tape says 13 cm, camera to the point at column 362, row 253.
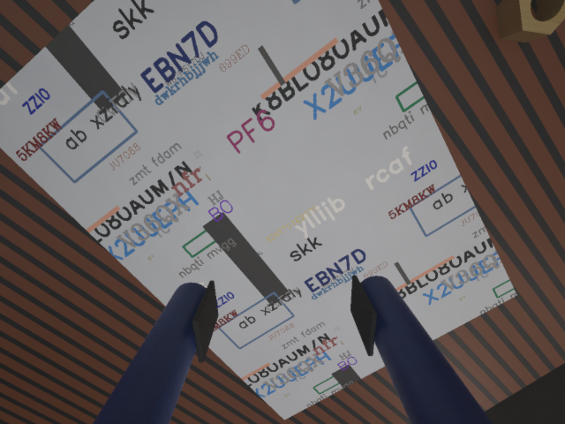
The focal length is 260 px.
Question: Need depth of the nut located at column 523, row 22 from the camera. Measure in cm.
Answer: around 9.3 cm

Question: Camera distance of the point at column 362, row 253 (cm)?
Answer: 13 cm

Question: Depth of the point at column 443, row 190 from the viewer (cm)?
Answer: around 12.2 cm

